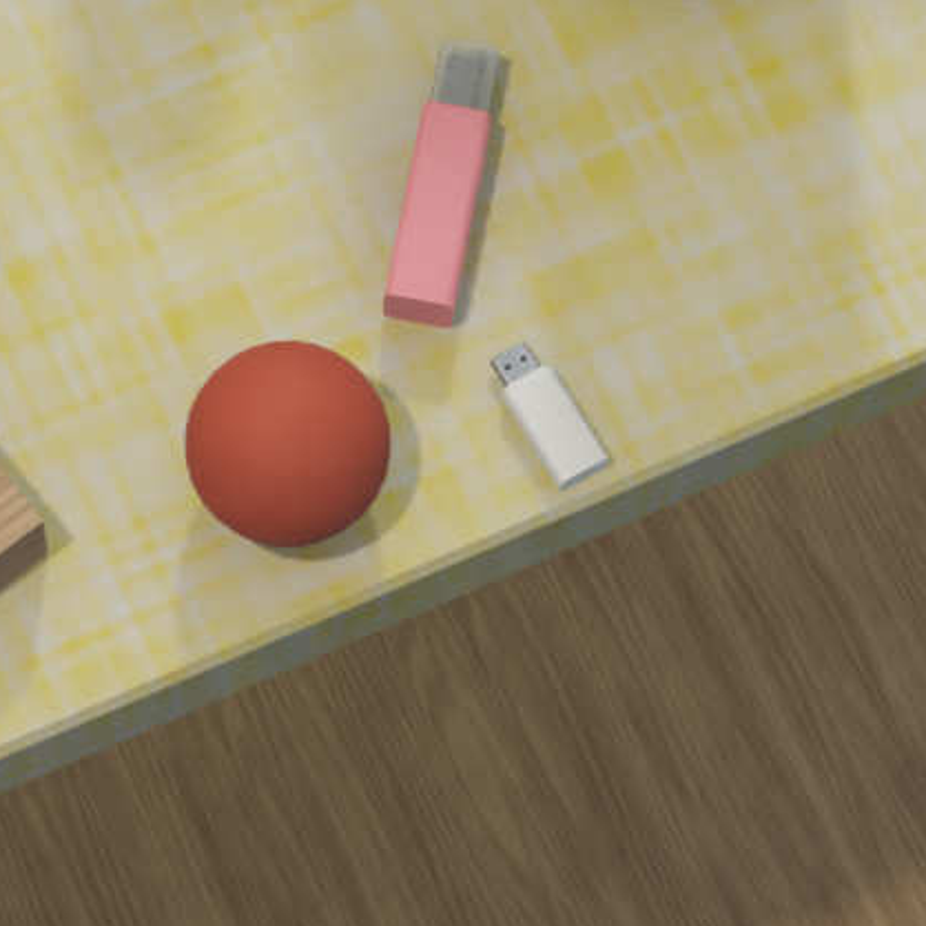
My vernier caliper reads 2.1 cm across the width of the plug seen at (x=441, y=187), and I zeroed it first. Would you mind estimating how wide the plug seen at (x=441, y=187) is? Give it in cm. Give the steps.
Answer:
Physical size = 2.1 cm (as stated)
No estimate is needed, so the answer is 2.1 cm.
